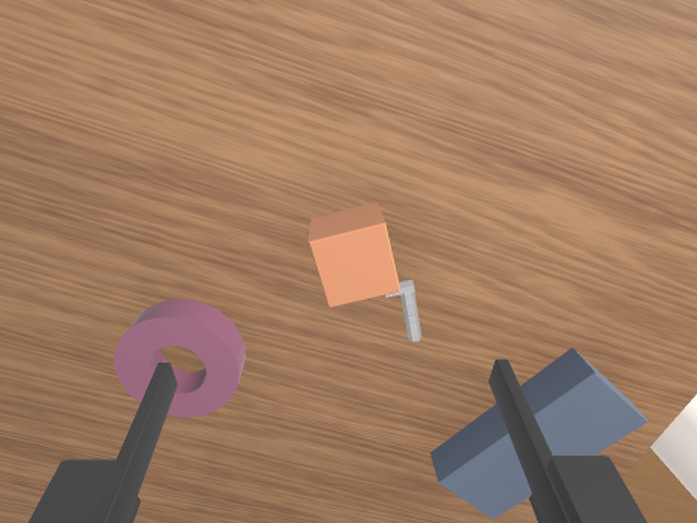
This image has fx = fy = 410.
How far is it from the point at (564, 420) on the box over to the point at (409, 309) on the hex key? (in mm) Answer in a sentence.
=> A straight line from the point at (564, 420) on the box to the point at (409, 309) on the hex key would be 109 mm long.
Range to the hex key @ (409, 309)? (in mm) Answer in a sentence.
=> In camera coordinates, the hex key @ (409, 309) has a depth of 223 mm.
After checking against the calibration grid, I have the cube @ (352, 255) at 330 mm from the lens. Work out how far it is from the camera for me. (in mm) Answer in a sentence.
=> The distance between the lens and the cube @ (352, 255) is 330 mm.
